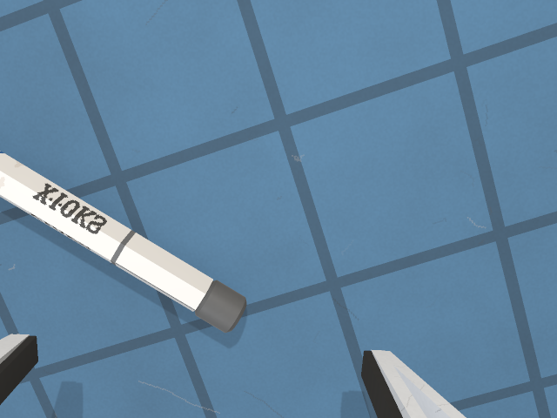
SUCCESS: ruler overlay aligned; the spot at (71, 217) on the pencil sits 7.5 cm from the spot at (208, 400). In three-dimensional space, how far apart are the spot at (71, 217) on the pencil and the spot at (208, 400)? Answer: 7.5 cm
